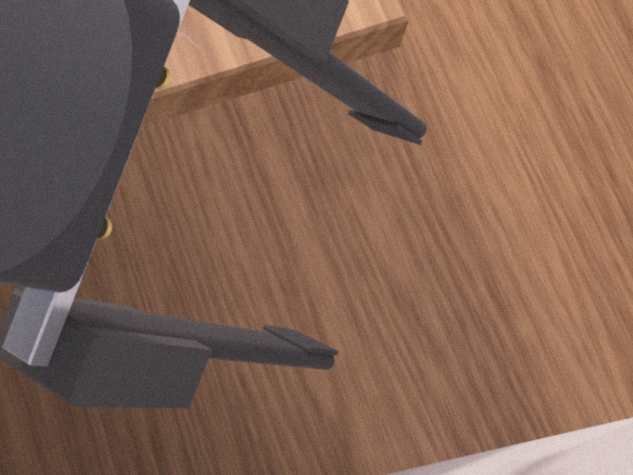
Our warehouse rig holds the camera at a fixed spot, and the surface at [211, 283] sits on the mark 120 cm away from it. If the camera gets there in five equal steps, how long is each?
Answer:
24 cm
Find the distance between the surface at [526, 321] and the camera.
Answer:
121.9 cm
